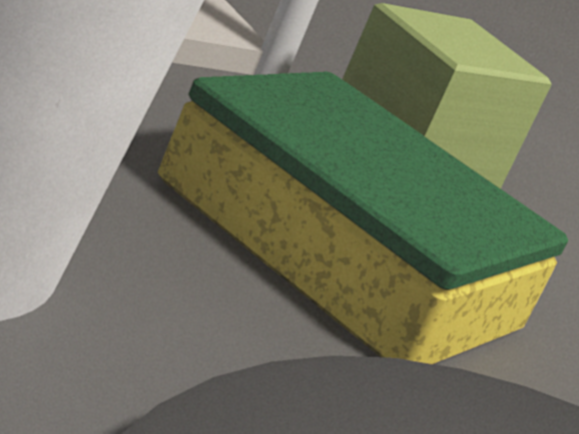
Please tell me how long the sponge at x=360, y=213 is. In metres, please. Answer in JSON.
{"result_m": 0.103}
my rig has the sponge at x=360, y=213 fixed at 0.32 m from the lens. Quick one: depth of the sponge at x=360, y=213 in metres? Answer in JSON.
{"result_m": 0.32}
